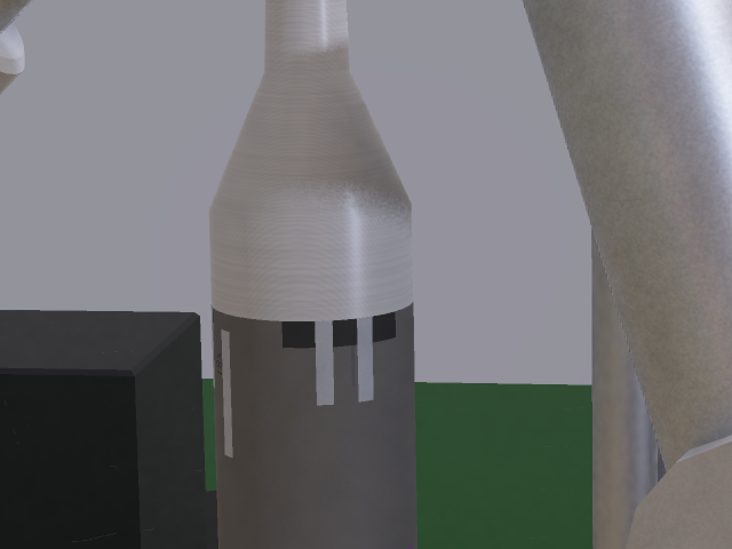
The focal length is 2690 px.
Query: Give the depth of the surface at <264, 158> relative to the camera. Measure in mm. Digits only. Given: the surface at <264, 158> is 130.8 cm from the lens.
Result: 1308
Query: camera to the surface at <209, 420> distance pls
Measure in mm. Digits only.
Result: 7065
